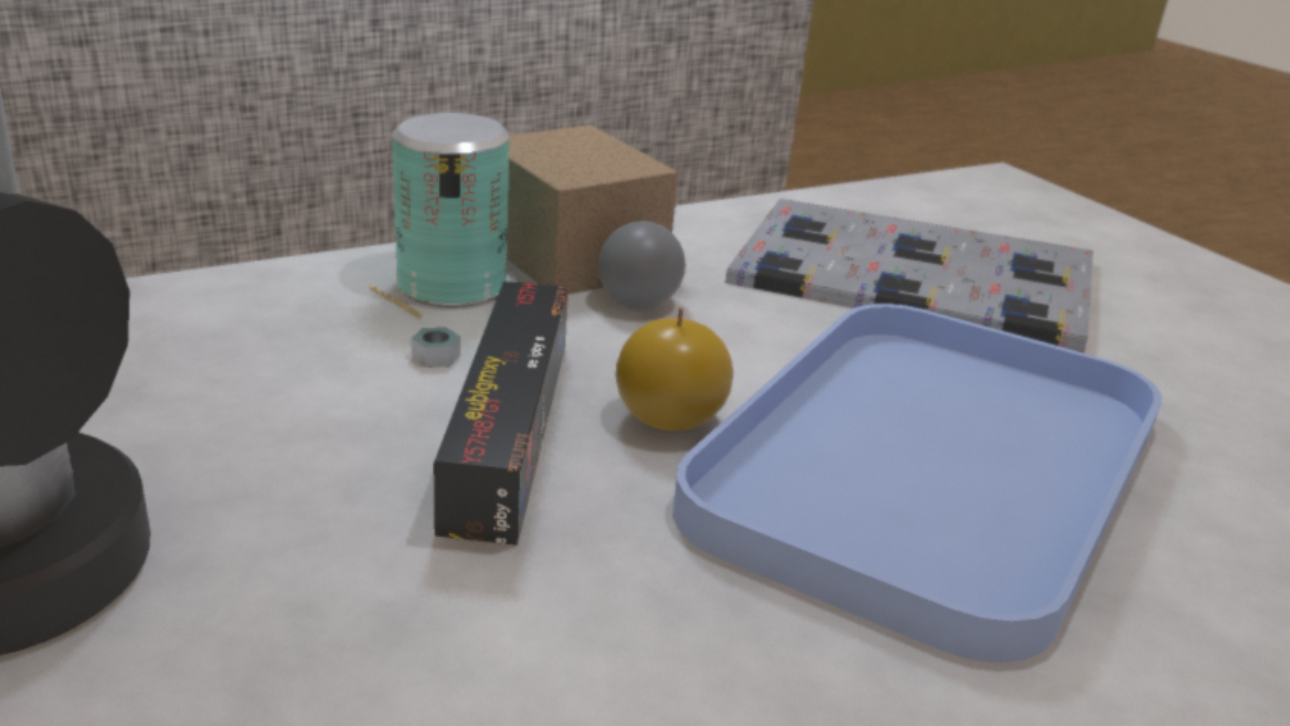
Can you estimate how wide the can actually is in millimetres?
The true width of the can is 71 mm.
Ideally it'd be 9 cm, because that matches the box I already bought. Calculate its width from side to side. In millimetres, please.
For the can, the width is 71 mm.
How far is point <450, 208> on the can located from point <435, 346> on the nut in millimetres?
From point <450, 208> on the can to point <435, 346> on the nut it is 97 mm.
